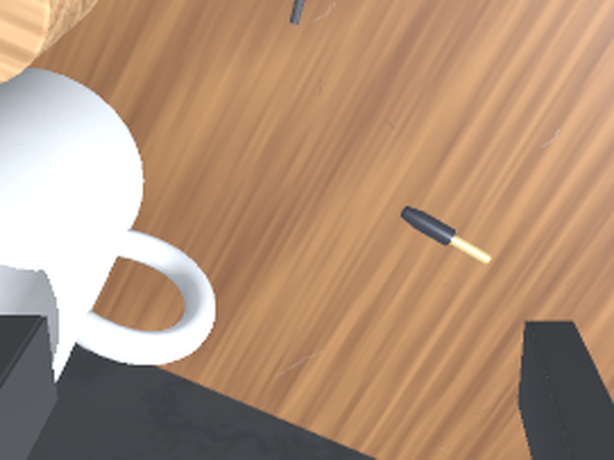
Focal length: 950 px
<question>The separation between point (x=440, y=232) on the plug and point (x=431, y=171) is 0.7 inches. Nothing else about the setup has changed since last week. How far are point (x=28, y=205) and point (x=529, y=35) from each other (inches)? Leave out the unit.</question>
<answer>5.3</answer>
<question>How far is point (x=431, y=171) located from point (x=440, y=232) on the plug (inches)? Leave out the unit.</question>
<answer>0.7</answer>
